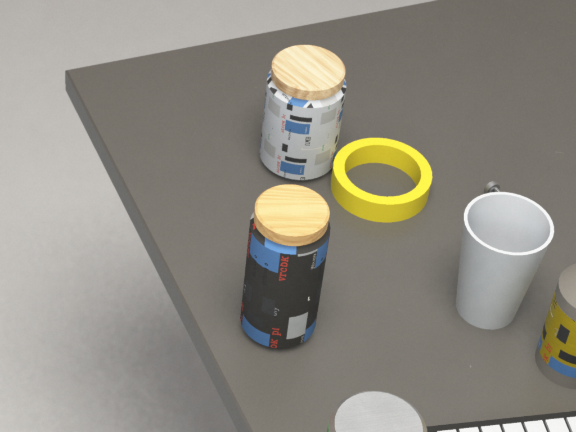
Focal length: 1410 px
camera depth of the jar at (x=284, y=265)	1153 mm.
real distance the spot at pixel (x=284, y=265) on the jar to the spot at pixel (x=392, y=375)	151 mm.
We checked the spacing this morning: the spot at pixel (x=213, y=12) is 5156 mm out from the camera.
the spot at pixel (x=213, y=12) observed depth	5156 mm.
